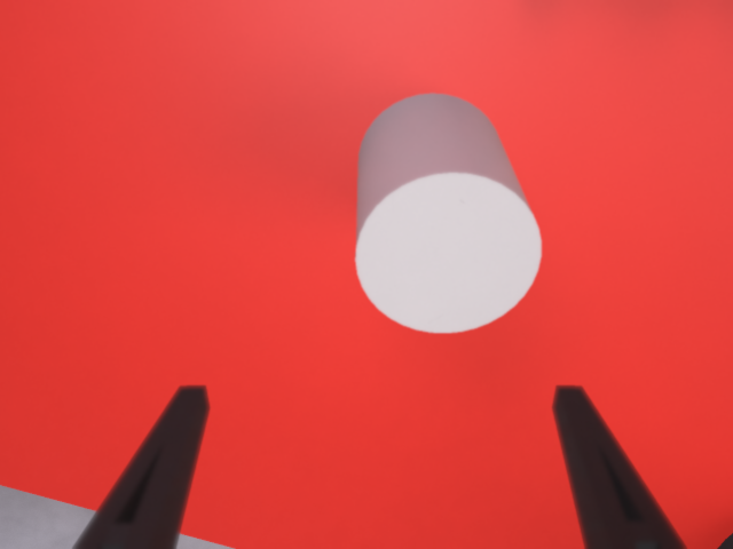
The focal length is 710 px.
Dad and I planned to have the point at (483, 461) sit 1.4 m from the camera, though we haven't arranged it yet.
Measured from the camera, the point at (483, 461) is 0.27 m away.
